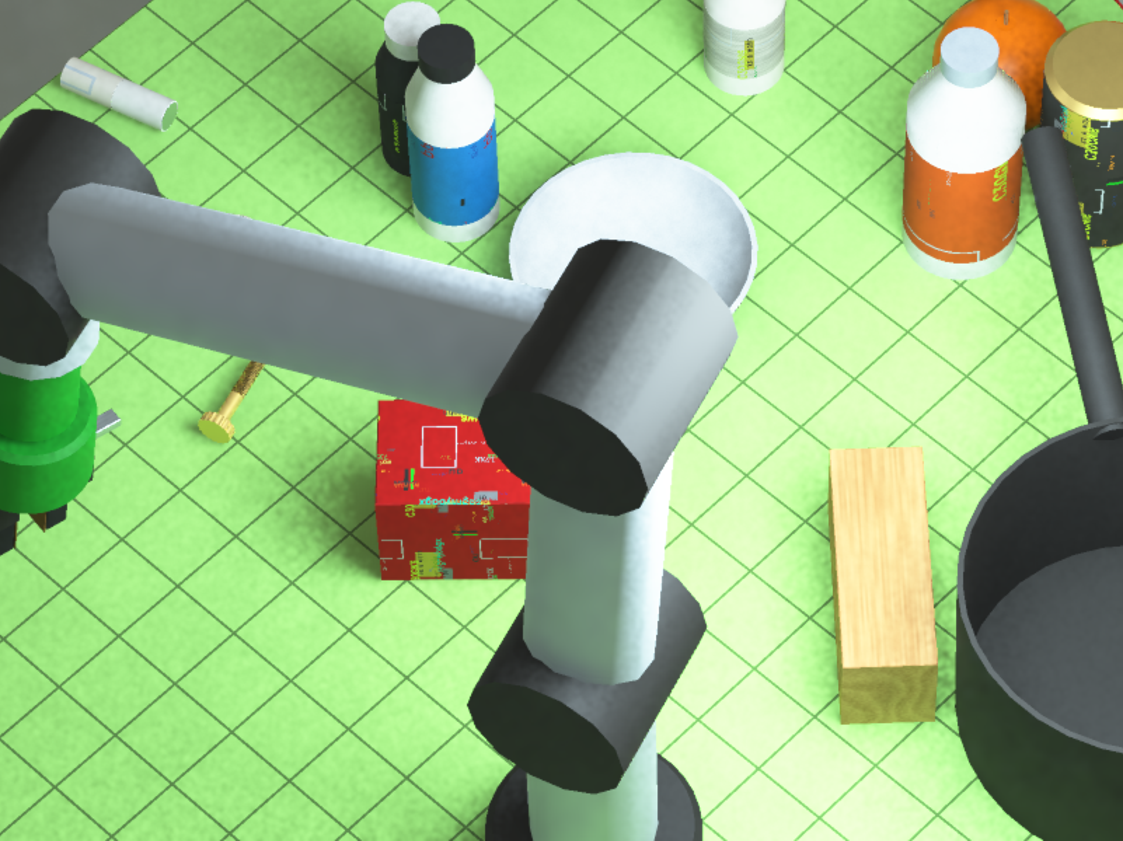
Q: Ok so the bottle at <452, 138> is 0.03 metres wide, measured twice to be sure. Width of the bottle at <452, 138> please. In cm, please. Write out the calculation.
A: Physical size = 3.0 cm (from the question)
No estimate is needed, so the answer is 3.0 cm.
